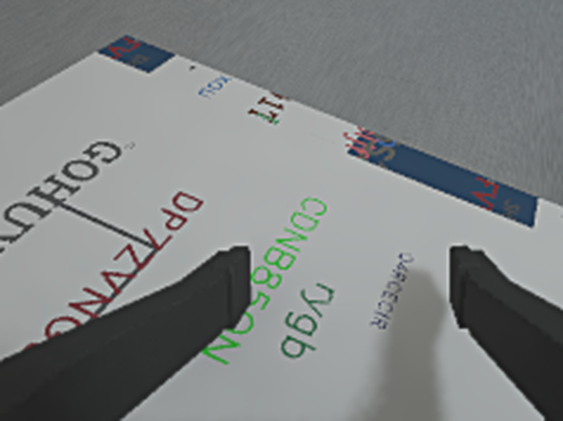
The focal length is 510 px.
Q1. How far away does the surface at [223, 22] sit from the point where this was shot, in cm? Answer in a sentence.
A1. The surface at [223, 22] has a depth from the camera of 27.8 centimetres.

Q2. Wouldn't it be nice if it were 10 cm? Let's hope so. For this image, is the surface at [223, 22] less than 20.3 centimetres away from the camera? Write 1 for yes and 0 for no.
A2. 0

